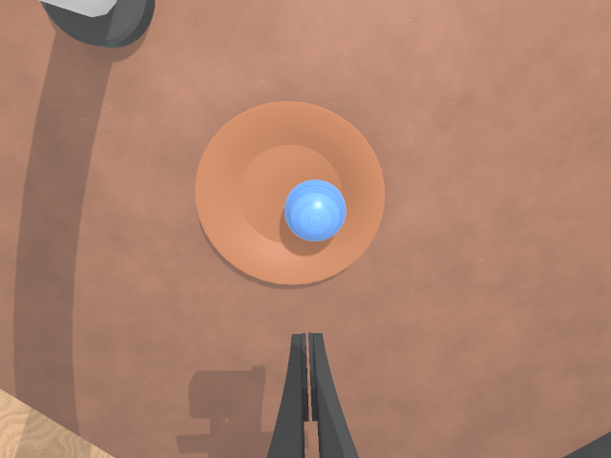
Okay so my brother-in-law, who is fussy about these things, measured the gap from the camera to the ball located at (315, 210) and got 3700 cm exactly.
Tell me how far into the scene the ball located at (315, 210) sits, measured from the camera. I think there's been a mix-up: it looks like 29.8 cm, not 3700 cm.
